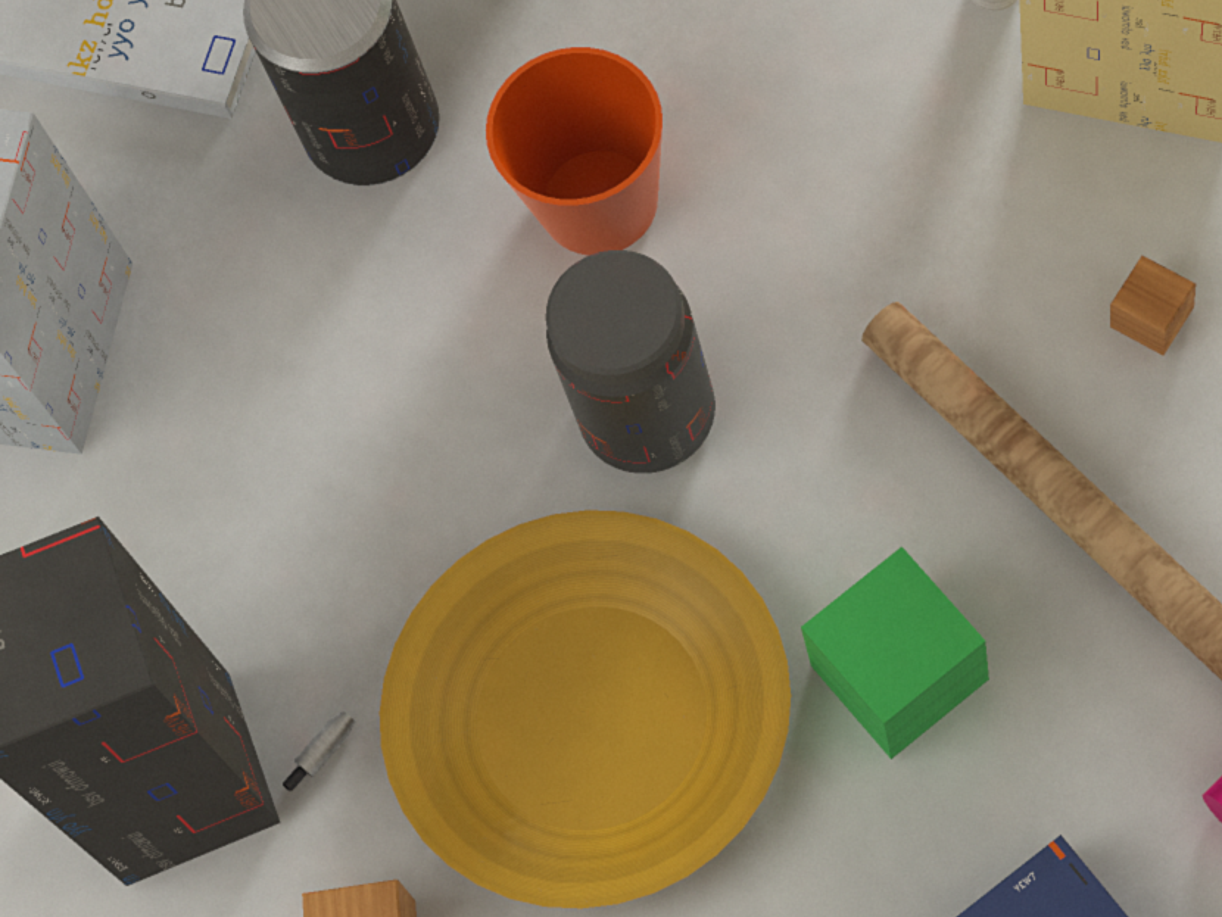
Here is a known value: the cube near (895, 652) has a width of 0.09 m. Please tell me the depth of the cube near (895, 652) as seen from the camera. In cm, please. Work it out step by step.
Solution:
Actual size = 9.0 cm, as given
Endpoints: (839, 698), (953, 605)
Apparent size = √((953 - 839)² + (698 - 605)²) = 147 px
Focal length ≈ 3170 px
Distance from the camera = focal length × actual size / apparent size = 3170 × 9.0 / 147 = 194.1 cm
